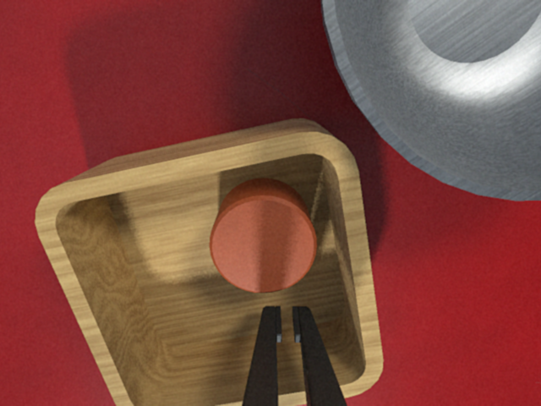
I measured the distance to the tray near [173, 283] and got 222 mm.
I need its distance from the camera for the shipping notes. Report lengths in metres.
0.222 meters
